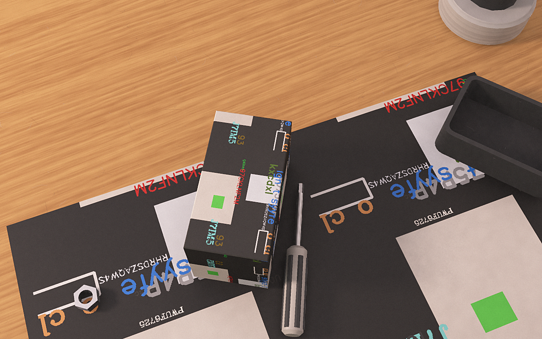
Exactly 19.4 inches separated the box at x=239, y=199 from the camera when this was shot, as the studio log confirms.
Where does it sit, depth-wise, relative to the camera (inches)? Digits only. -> 19.4
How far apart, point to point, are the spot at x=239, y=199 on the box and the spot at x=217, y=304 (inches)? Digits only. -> 4.1
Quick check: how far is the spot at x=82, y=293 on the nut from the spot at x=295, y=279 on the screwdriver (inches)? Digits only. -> 7.3
